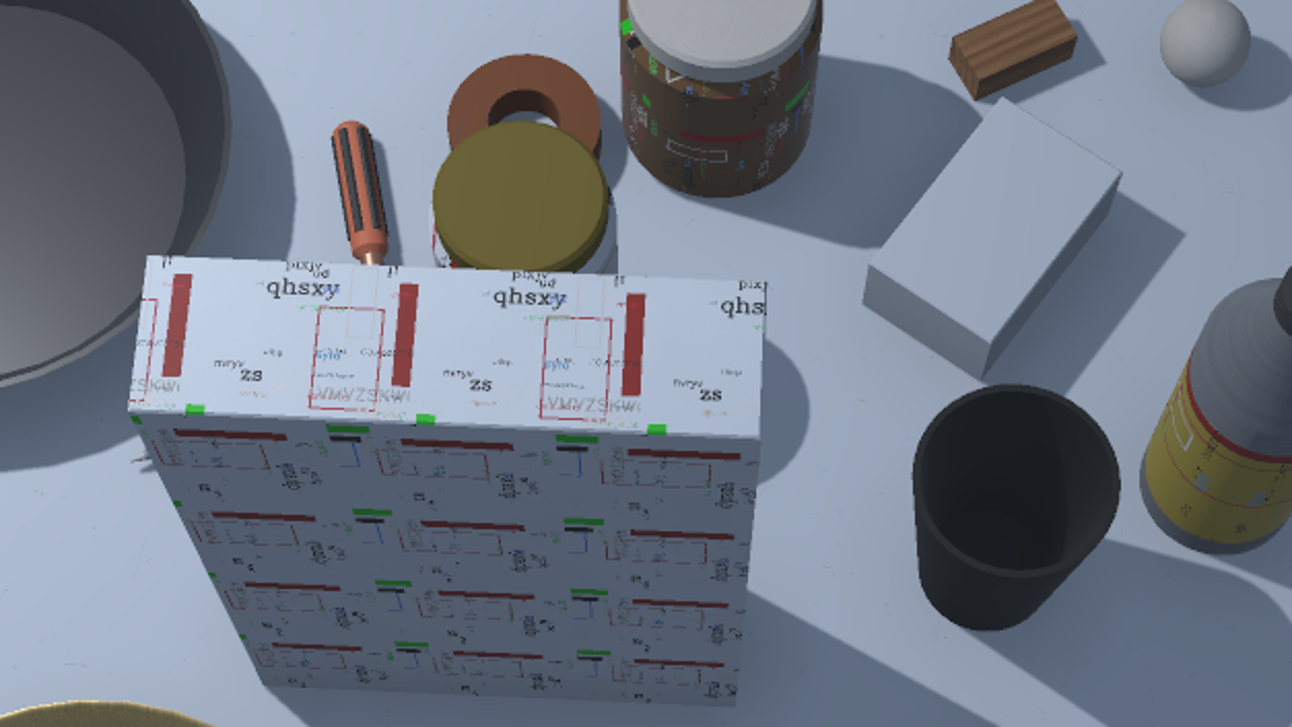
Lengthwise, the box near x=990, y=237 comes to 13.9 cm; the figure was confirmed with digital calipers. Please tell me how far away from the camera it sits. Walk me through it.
True size ≈ 13.9 cm, as given
Edge pixels: (913, 337), (1066, 138)
Apparent size = √((1066 − 913)² + (337 − 138)²) = 251 px
Focal length ≈ 2540 px
Distance = focal length × true size / apparent size = 2540 × 13.9 / 251 = 140.7 cm
